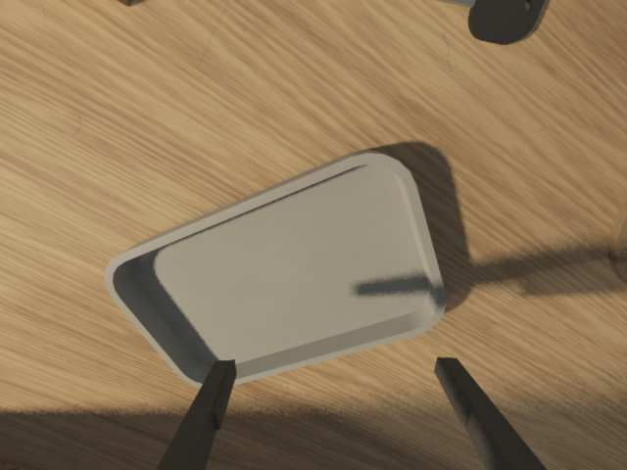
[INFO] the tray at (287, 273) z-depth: 139 millimeters
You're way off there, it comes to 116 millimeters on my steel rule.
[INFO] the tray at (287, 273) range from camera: 116 millimeters
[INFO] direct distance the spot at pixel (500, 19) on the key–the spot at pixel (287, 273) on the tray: 114 millimeters
